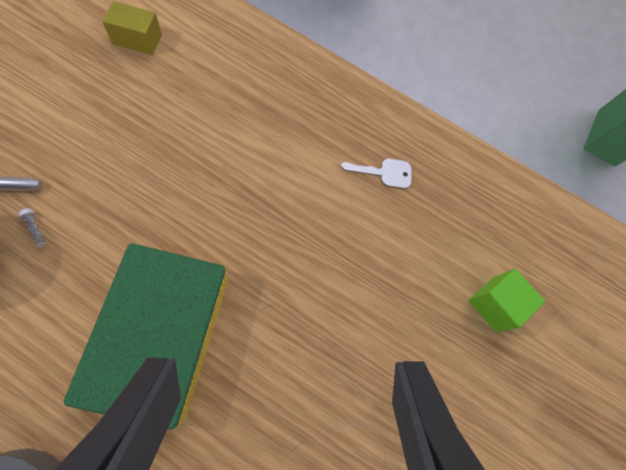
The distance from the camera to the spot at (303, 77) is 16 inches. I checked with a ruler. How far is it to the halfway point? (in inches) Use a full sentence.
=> That comes to 8 inches.
